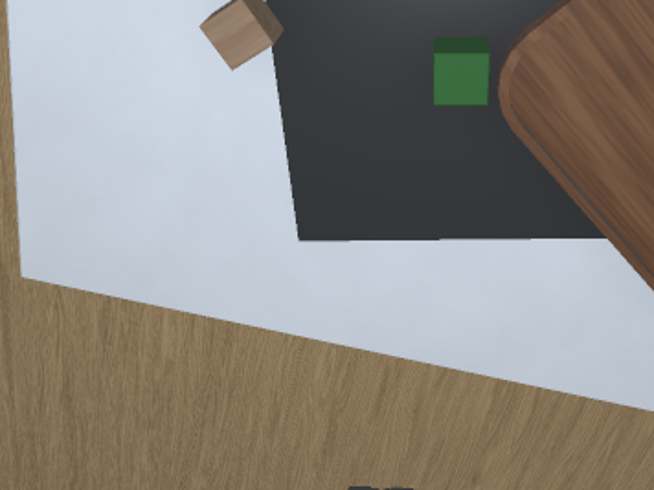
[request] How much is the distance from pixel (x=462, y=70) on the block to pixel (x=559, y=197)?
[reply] 0.126 m
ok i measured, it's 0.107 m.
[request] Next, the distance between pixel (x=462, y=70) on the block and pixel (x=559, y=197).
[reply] 0.107 m
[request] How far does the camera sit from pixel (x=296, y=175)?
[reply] 0.414 m
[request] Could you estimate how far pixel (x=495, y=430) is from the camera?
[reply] 1.241 m
